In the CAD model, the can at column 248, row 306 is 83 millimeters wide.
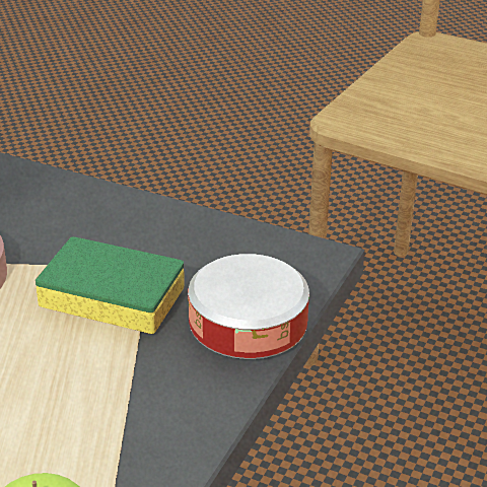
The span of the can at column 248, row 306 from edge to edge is 83 millimeters.
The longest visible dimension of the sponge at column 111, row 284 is 102 millimeters.
